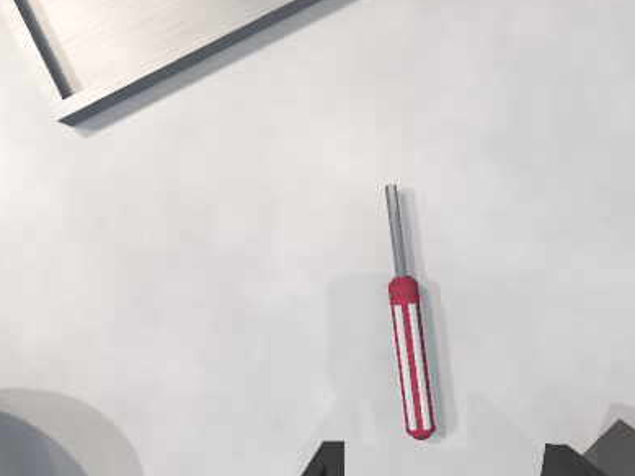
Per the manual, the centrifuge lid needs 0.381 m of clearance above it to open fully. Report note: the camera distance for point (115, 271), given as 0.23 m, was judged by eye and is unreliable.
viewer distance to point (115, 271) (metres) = 0.201
